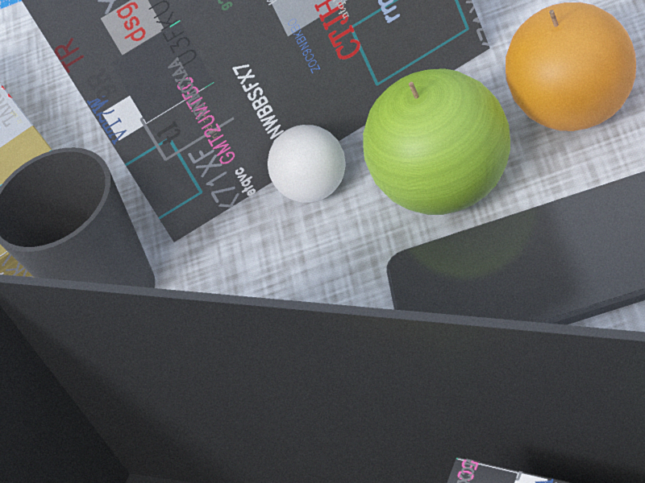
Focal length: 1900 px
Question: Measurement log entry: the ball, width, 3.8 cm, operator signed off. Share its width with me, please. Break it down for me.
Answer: Actual size = 3.8 cm (as stated)
Answer: 3.8 cm
